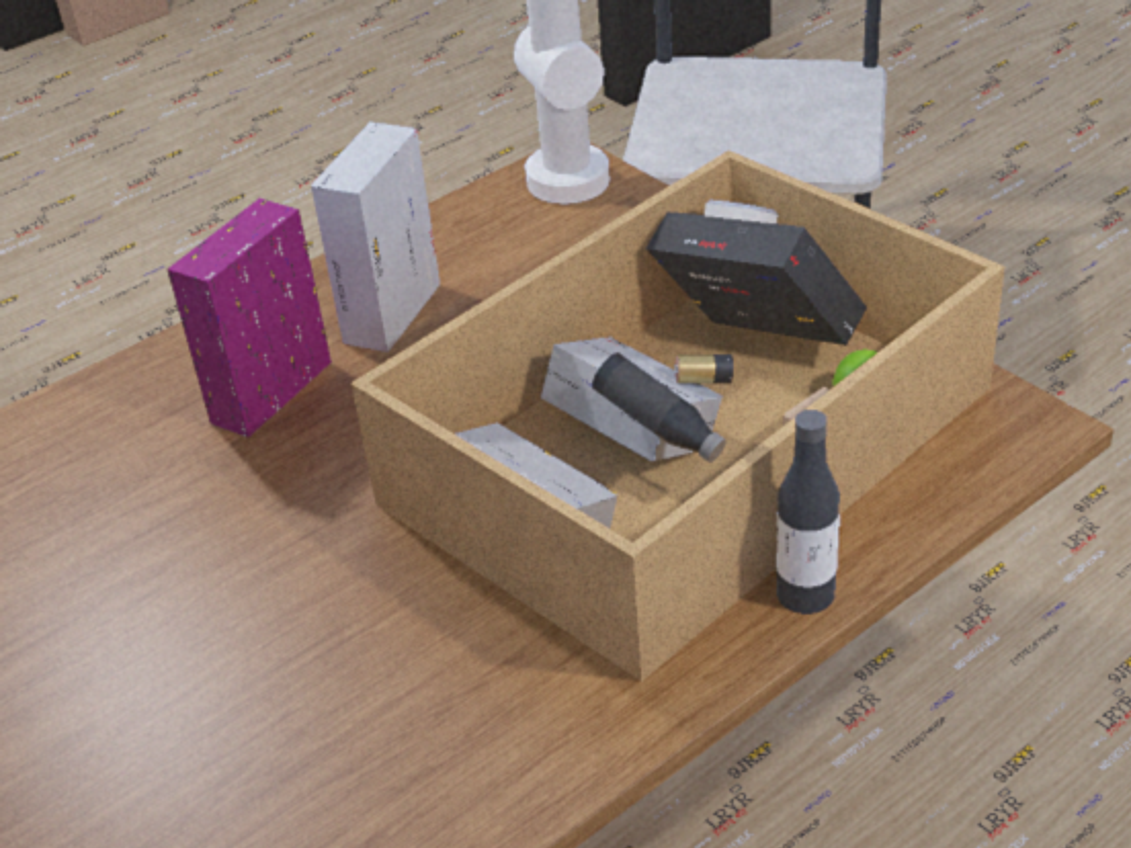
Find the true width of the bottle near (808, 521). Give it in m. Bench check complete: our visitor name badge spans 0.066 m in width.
0.06 m
